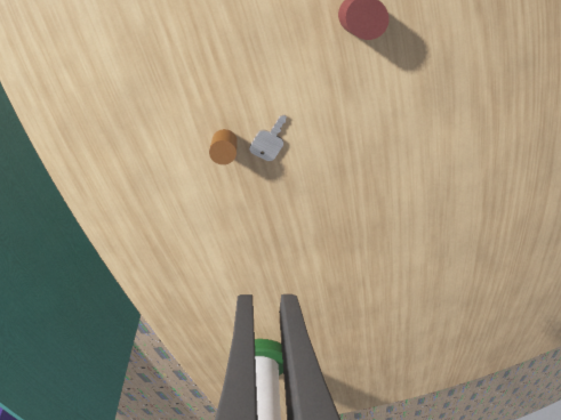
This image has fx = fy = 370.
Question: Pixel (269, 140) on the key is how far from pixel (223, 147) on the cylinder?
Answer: 4.5 centimetres.

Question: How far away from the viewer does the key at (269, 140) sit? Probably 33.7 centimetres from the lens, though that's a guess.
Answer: 32.5 centimetres.

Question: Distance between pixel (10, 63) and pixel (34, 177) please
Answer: 53.5 centimetres.

